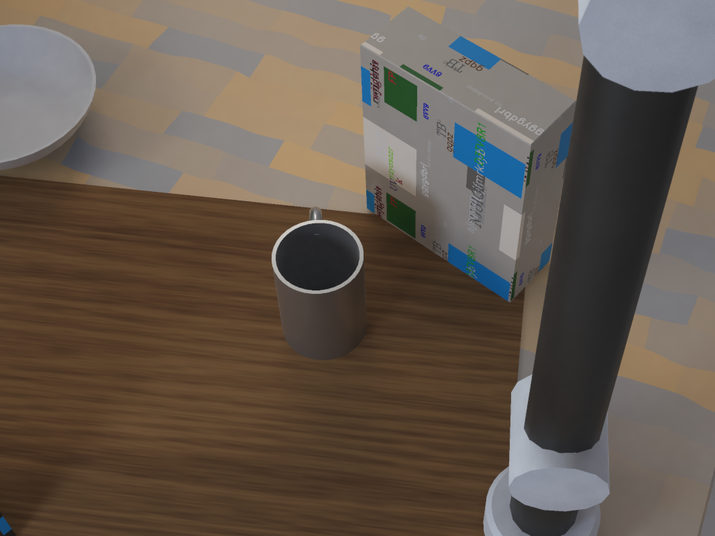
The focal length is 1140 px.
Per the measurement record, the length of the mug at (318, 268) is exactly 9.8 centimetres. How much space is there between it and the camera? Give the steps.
Physical span = 9.8 cm (from the question)
Opposite edges: (310, 209), (333, 358)
Span in pixels = √((333 - 310)² + (358 - 209)²) = 151 px
Distance = focal length × physical span / span in pixels = 1140 × 9.8 / 151 = 74.0 cm
